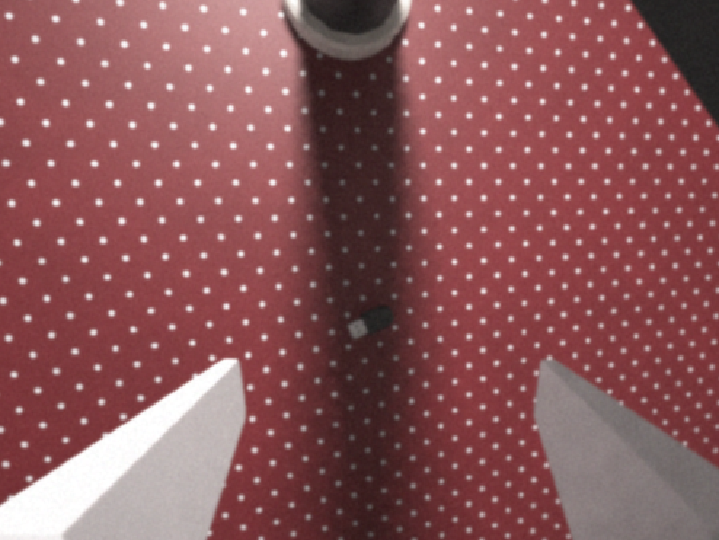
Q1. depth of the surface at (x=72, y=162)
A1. 33.9 cm

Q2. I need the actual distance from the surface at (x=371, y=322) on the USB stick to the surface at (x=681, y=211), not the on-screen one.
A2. 30.1 cm

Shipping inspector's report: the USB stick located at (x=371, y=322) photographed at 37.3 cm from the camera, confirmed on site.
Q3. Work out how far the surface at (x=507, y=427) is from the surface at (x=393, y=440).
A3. 10.3 cm

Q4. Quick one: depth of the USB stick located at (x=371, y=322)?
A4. 37.3 cm

